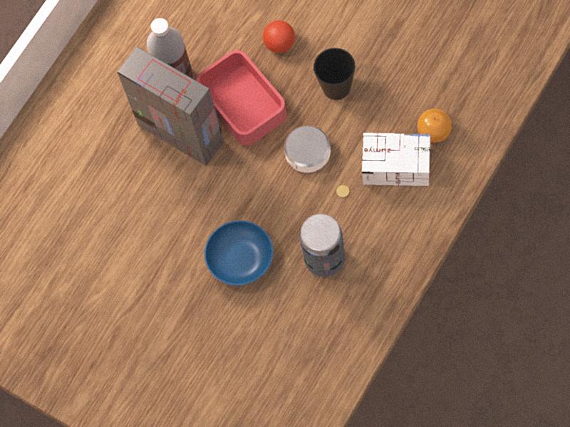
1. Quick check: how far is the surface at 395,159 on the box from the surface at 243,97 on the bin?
roughly 0.34 metres
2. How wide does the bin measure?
roughly 0.12 metres
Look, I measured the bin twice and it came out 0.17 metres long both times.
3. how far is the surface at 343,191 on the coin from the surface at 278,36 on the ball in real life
roughly 0.32 metres
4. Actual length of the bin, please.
0.17 metres
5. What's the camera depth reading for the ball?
roughly 2.99 metres
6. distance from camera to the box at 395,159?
roughly 2.88 metres
